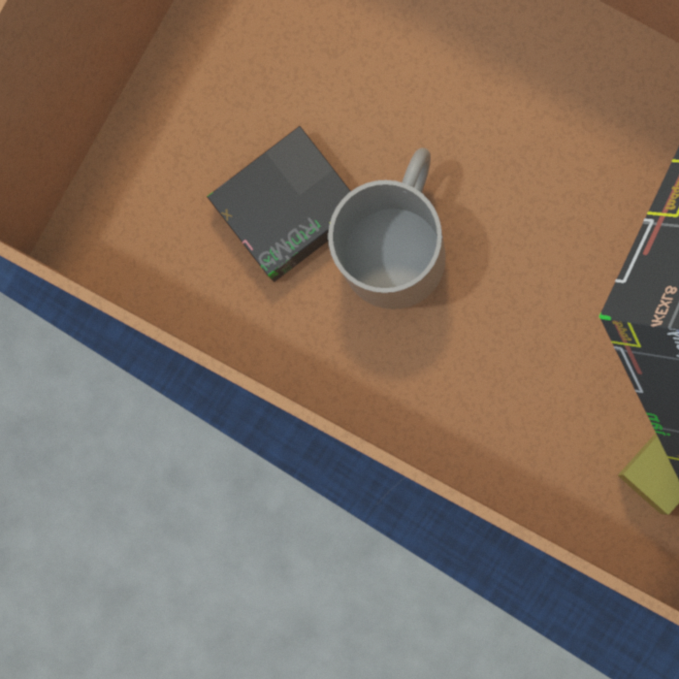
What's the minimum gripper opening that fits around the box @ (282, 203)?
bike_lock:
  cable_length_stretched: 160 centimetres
8.8 centimetres.
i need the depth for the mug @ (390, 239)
98.7 centimetres.
